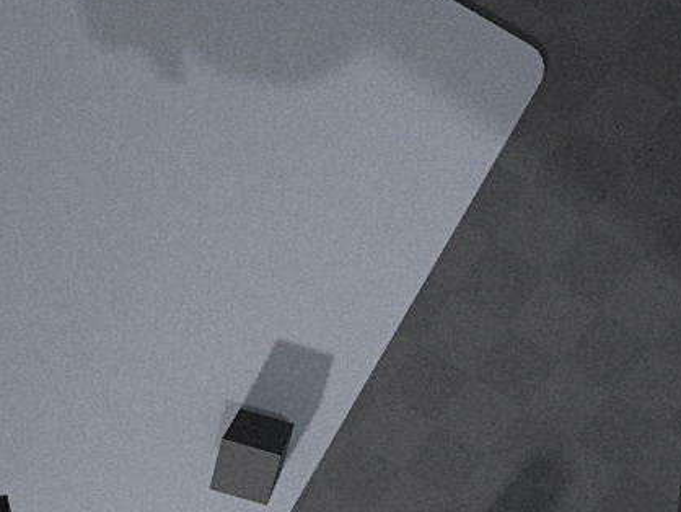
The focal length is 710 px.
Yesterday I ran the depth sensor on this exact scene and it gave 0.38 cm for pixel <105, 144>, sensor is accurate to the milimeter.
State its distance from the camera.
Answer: That 0.38 cm doesn't fit this picture. I'd estimate 29.1 cm.
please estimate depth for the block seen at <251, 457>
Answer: 29.3 cm.
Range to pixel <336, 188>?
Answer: 28.1 cm.
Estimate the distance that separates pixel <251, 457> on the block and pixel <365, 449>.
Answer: 5.2 cm.
